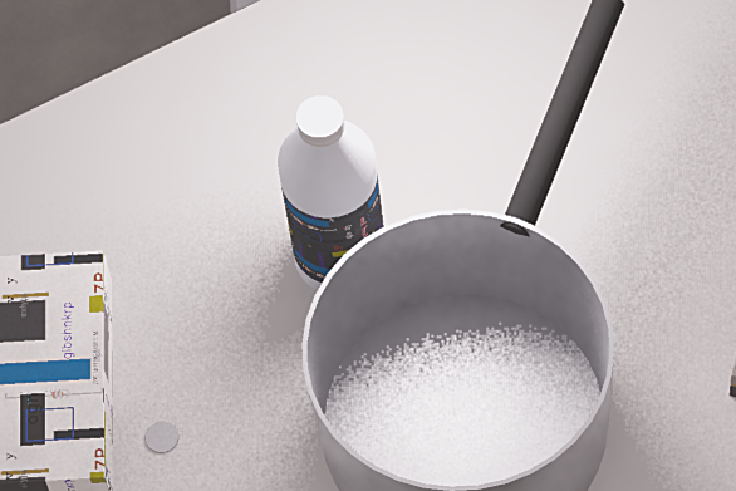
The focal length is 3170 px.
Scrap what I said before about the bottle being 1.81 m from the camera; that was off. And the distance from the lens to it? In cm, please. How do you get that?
True span ≈ 6.2 cm
Opposite edges: (284, 198), (378, 182)
Span in pixels = √((378 − 284)² + (198 − 182)²) = 95 px
Distance = focal length × true span / span in pixels = 3170 × 6.2 / 95 = 206.9 cm
